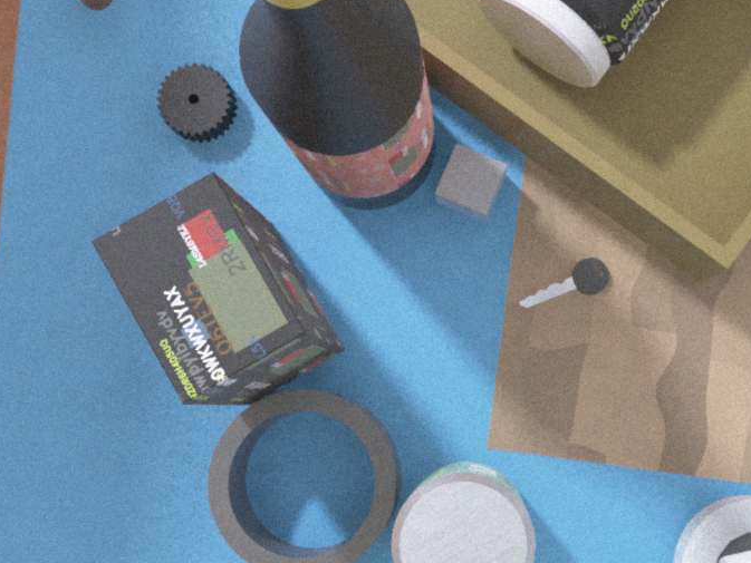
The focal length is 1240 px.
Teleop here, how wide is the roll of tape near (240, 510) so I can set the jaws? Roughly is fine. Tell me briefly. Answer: The width across the roll of tape near (240, 510) works out to 10 cm.
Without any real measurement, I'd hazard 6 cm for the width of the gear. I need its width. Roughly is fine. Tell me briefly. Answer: Edge to edge, the gear spans 4 cm.
